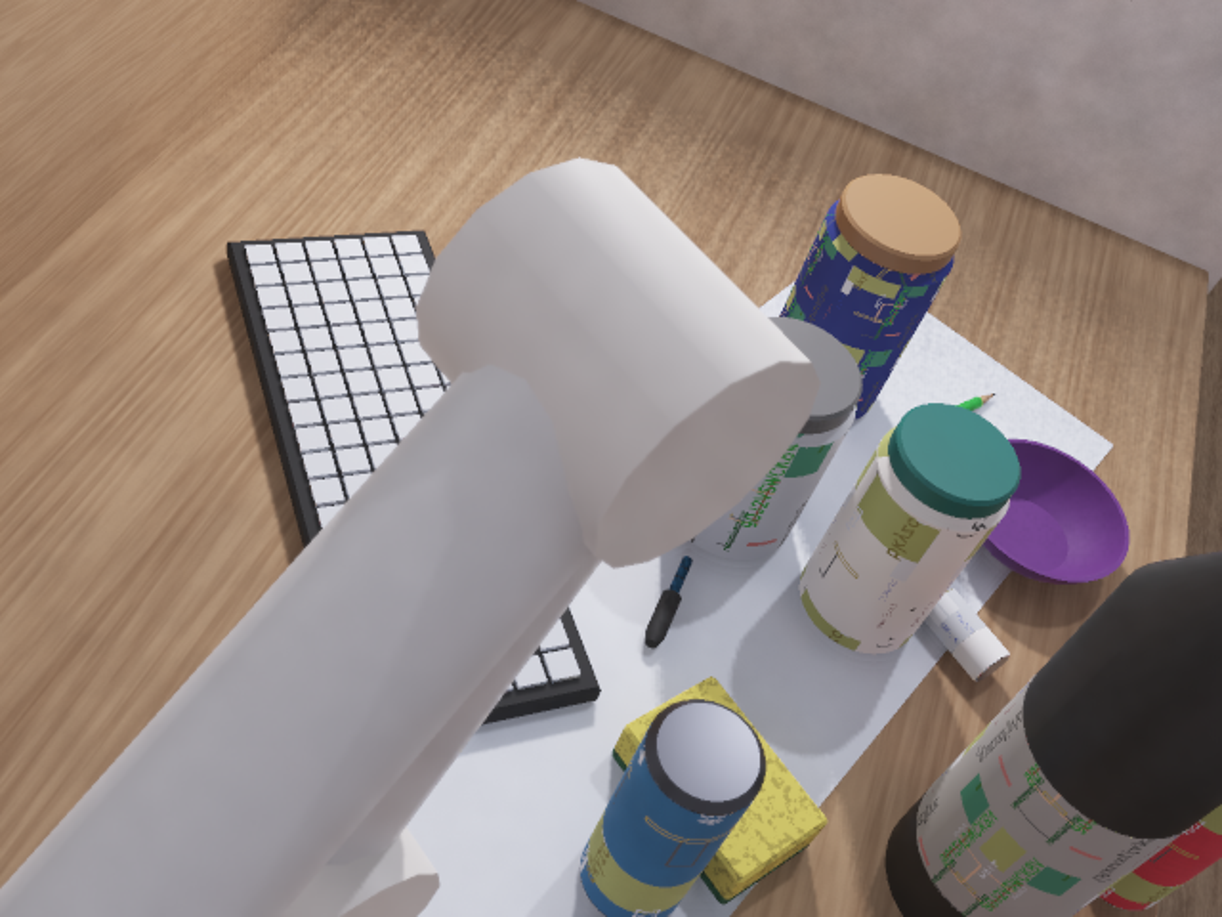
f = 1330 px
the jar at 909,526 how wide 2.8in, roughly.
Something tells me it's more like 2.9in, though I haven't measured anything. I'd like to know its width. Something like 2.8in.
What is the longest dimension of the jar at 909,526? I'd put the jar at 909,526 at 6.1in.
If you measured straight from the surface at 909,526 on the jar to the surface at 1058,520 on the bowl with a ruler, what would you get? Around 9.3in.
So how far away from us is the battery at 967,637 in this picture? The battery at 967,637 sits about 30.4in away.
